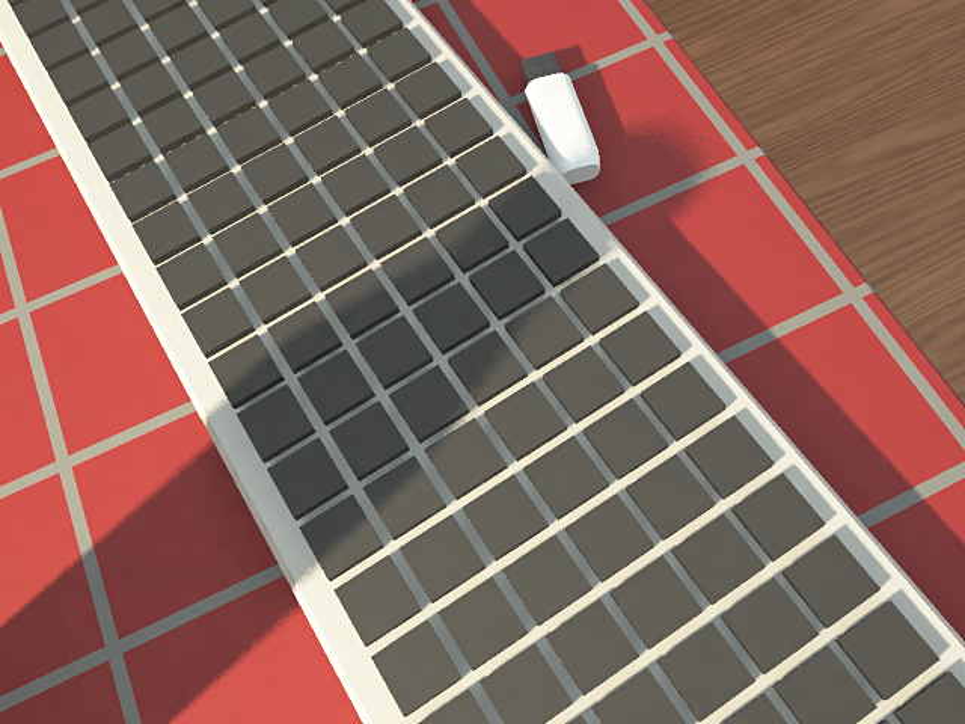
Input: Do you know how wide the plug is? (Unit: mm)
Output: Something like 15 millimetres.
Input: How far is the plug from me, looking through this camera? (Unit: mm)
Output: 283 millimetres, roughly.
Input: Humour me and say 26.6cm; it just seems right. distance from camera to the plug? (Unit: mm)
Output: I'd estimate 283 millimetres.
